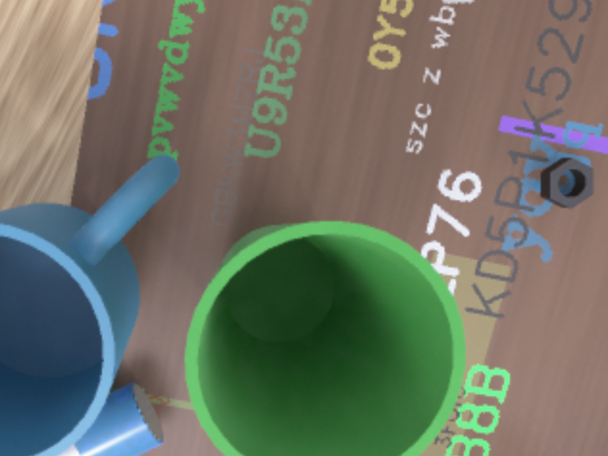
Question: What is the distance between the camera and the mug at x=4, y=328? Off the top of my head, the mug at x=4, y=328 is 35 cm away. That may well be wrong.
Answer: 26.8 cm.

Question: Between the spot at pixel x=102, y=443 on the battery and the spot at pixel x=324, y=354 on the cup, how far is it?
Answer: 8.6 cm.

